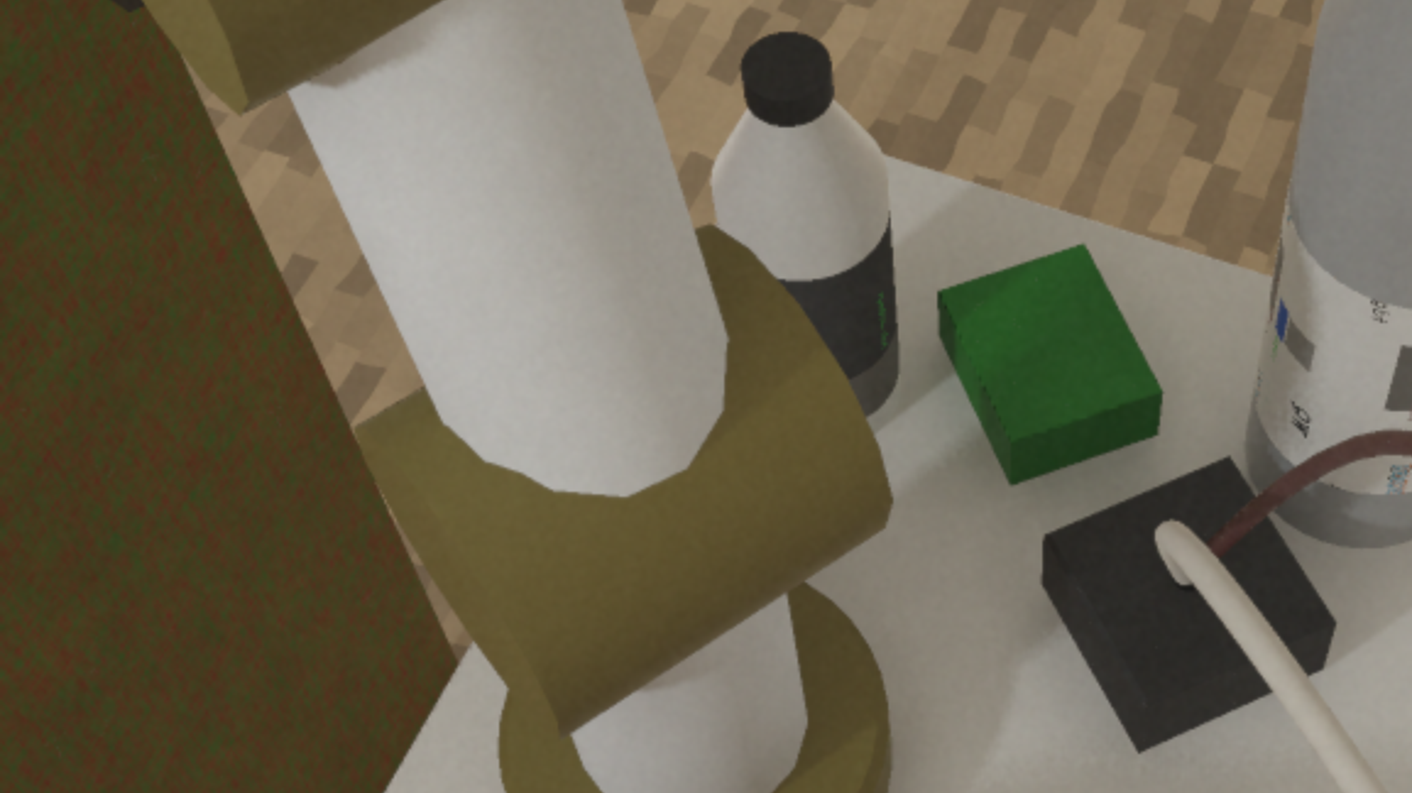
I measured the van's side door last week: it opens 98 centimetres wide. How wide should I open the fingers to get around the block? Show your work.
Depth: about 87.3 cm
Edge pixels: (969, 400), (1126, 325)
Apparent size = sqrt((1126 - 969)^2 + (400 - 325)^2) = 174 px
Focal length: about 2250 px
Real size = depth * apparent size / focal length = 87.3 * 174 / 2250 = 6.8 cm
